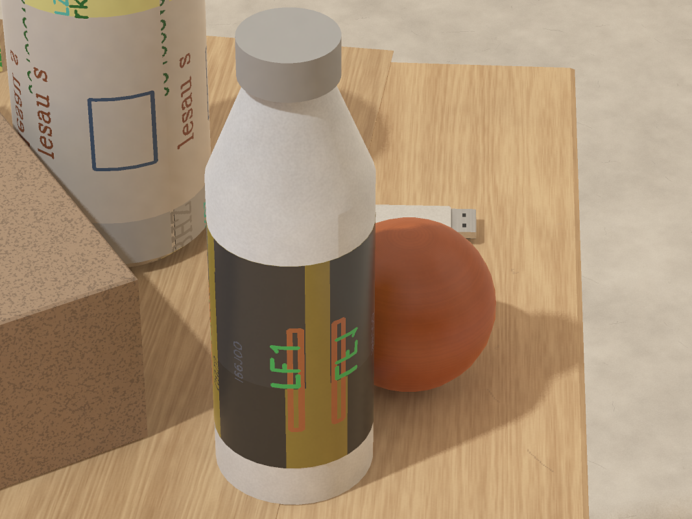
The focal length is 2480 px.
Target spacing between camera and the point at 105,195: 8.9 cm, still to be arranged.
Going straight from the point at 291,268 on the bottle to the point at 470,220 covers 17.7 cm.
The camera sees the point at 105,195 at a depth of 84.1 cm.
